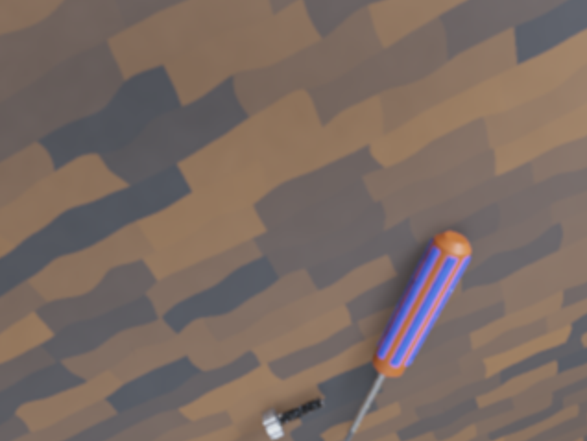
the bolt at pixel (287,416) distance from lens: 27.7 cm
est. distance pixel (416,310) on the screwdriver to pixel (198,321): 9.2 cm
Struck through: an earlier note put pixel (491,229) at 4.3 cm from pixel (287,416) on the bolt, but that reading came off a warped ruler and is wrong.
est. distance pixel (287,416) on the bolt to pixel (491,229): 12.5 cm
